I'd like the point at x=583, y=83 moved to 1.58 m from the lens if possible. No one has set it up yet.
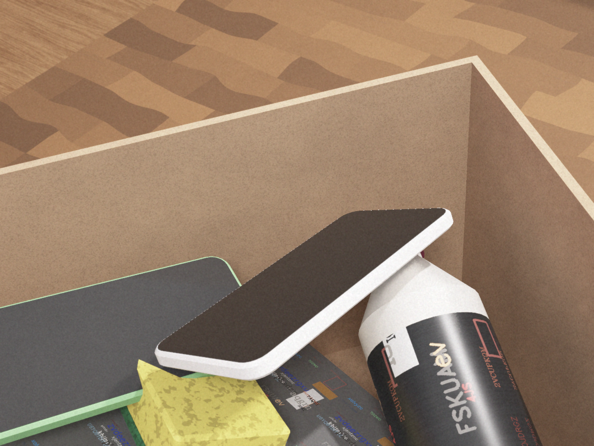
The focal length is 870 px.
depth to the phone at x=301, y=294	0.4 m
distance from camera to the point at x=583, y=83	0.82 m
